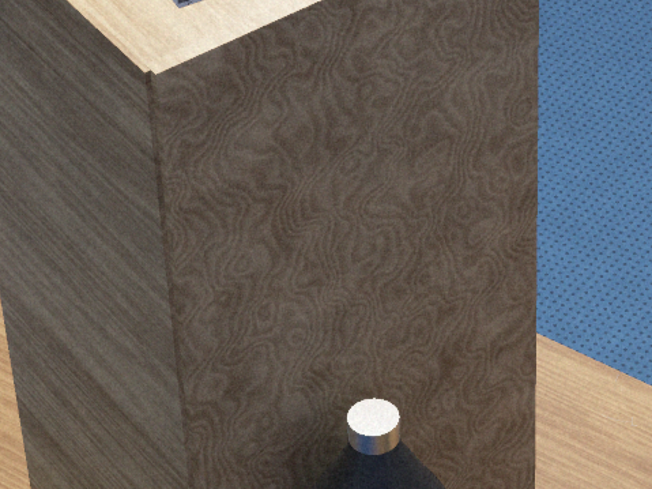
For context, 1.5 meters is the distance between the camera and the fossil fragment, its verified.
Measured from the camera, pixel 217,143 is 1.6 meters away.
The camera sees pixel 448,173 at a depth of 1.7 meters.
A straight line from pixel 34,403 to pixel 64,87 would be 0.3 meters long.
